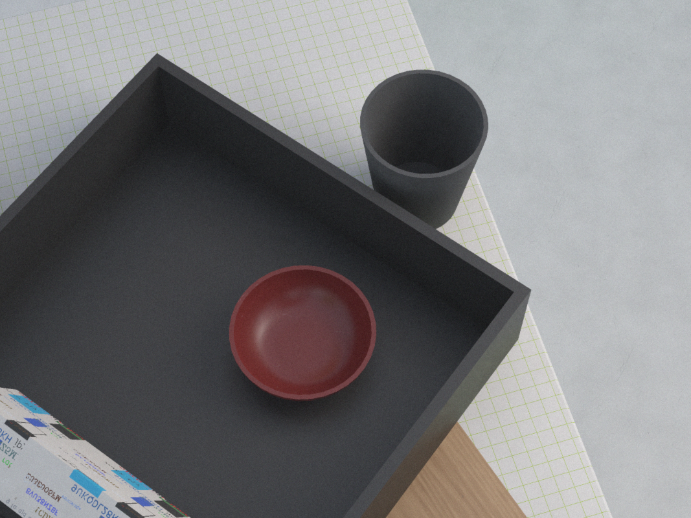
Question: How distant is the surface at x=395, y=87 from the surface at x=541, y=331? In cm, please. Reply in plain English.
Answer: Roughly 96 cm.

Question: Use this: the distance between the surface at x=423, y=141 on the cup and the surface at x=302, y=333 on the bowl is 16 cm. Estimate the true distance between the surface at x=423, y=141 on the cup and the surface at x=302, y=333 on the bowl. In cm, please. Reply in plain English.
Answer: I get 16 cm.

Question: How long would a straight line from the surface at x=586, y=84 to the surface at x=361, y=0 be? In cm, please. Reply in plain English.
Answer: 99.6 cm

